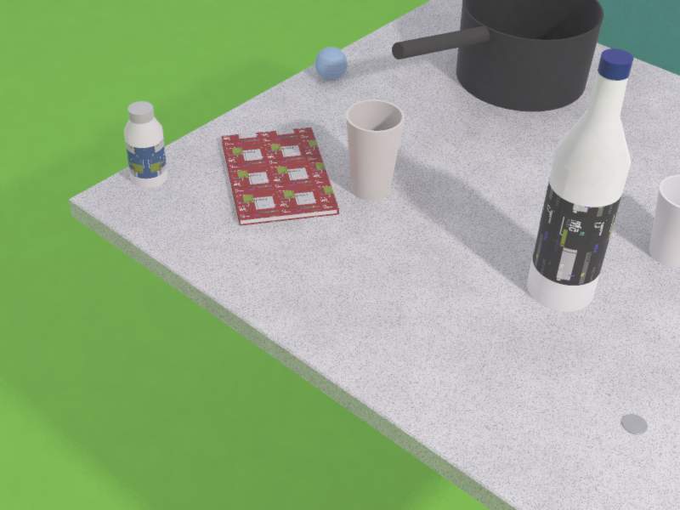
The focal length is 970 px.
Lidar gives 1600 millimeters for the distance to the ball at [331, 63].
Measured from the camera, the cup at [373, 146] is 1322 millimeters away.
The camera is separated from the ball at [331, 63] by 1600 millimeters.
